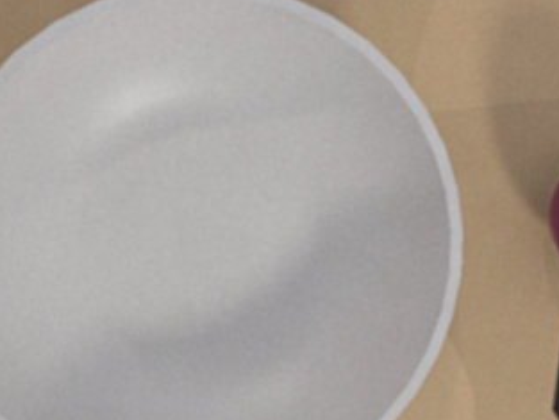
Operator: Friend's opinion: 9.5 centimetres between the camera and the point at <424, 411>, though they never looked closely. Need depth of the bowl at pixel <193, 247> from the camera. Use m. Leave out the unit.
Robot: 0.167
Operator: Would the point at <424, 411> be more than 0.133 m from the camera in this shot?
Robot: yep
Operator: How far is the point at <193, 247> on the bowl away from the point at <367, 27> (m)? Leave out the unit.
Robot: 0.077
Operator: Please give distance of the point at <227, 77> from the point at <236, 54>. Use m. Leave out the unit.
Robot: 0.007
